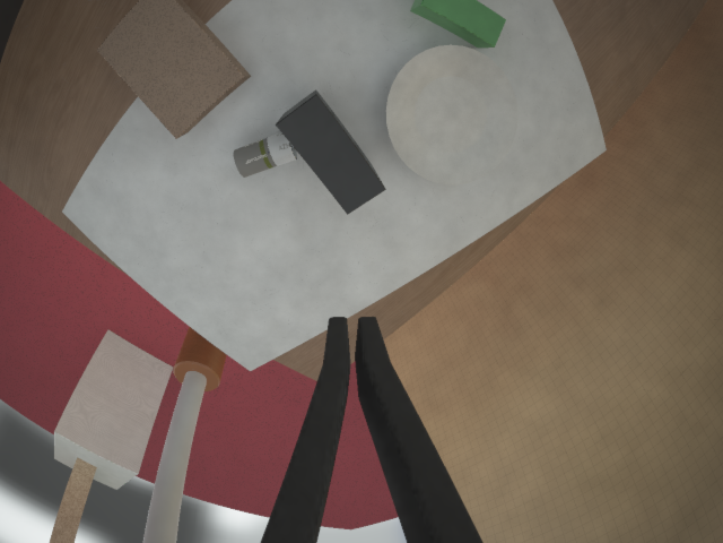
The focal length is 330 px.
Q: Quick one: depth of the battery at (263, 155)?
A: around 305 mm
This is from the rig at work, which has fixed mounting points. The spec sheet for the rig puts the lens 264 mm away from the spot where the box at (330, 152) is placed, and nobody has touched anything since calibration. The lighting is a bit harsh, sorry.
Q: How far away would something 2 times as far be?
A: 528 mm
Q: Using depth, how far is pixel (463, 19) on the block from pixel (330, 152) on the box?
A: around 193 mm
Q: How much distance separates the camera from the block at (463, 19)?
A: around 241 mm
